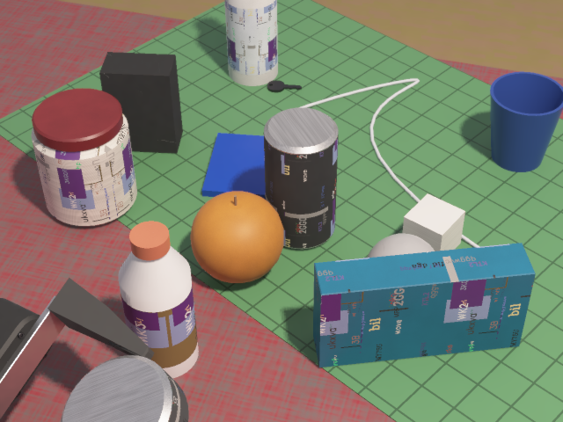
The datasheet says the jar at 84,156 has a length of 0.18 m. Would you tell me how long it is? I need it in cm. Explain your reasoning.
Actual size ≈ 18.0 cm (your figure)
There's nothing to calculate: the length is 18.0 cm.
